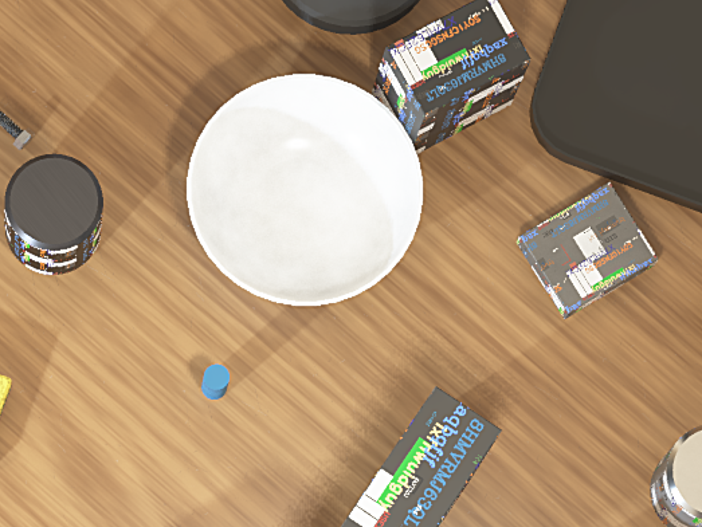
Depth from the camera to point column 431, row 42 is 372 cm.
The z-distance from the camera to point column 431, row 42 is 372 cm.
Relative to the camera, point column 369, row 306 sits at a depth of 384 cm.
